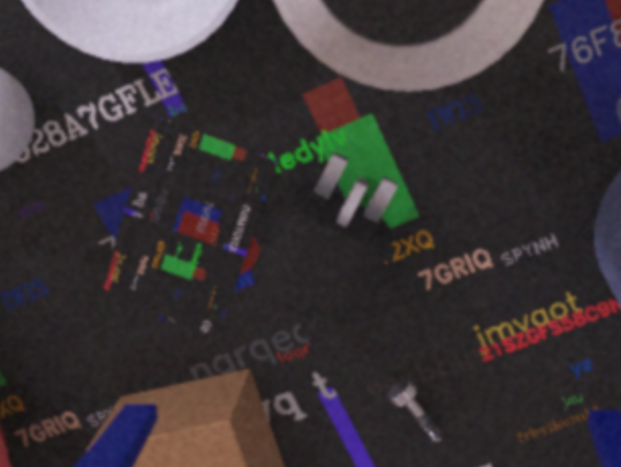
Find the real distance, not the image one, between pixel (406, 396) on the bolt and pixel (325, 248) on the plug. around 9.2 cm
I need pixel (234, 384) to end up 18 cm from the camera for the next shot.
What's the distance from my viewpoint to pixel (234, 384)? around 35 cm
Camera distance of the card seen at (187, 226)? around 33.8 cm
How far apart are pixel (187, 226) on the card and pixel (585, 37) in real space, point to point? around 18 cm
